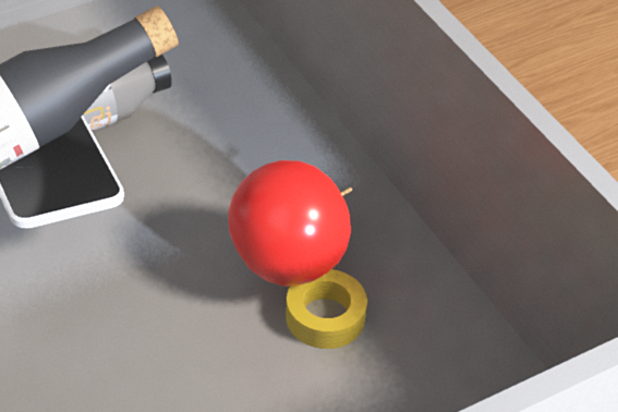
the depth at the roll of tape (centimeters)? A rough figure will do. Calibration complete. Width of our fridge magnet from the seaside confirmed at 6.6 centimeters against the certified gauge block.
approx. 87 centimeters
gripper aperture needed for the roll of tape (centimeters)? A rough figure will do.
approx. 5 centimeters
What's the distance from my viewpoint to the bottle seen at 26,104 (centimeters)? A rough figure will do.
approx. 86 centimeters
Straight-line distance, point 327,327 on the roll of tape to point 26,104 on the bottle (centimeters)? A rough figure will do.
approx. 24 centimeters
